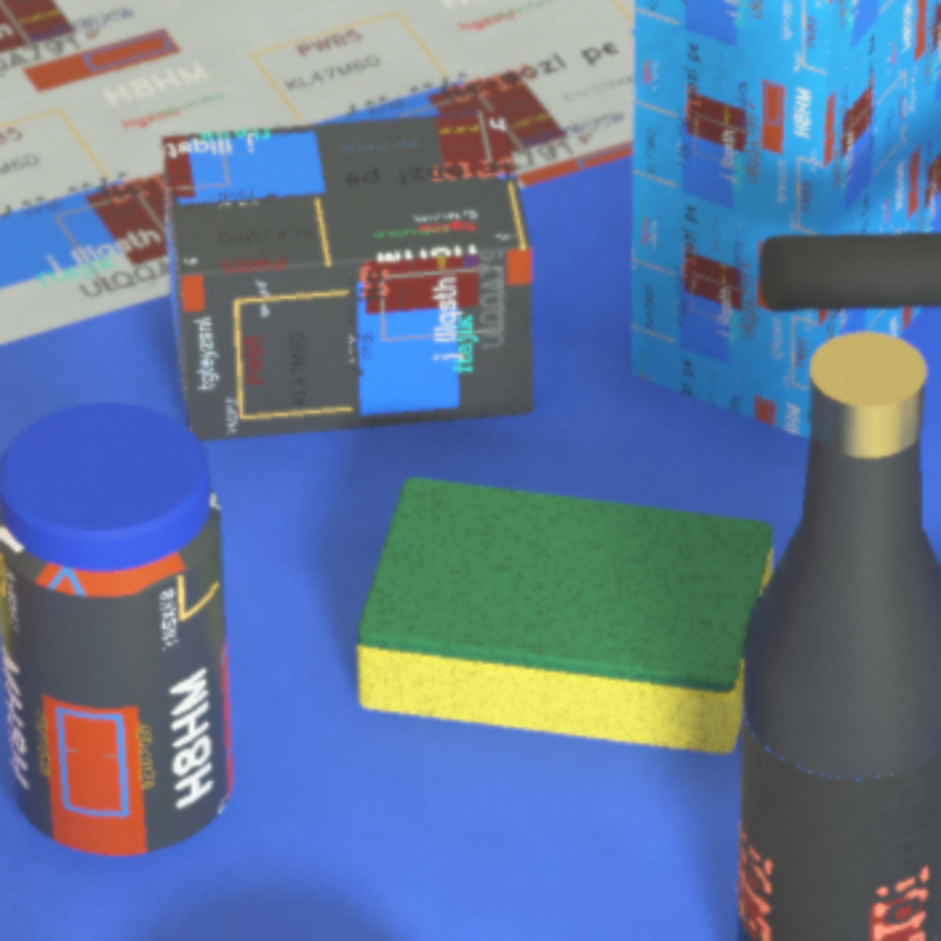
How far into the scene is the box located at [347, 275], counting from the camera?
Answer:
1.97 meters.
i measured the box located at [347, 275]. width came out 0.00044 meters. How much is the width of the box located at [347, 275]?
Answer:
I think there's been a mix-up: it looks like 0.11 meters, not 0.00044 meters.
